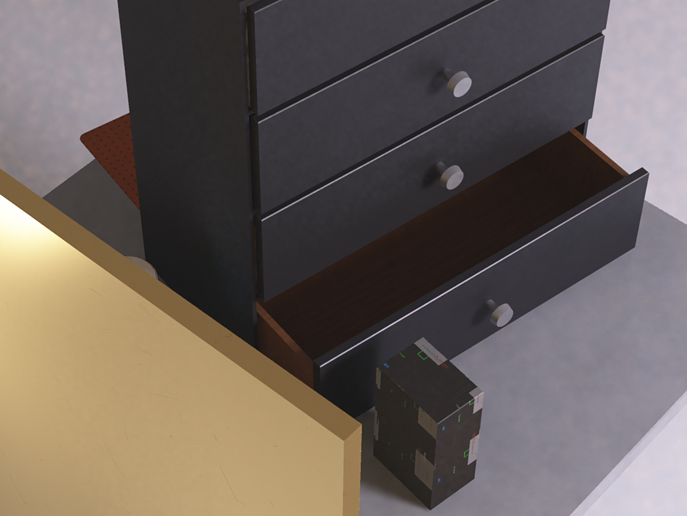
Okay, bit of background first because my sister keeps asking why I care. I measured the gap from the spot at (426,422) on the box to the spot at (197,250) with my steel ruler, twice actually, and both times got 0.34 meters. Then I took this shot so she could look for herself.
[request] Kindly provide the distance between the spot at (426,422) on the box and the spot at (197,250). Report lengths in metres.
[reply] 0.34 meters
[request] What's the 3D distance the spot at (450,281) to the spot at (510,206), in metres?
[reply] 0.27 meters
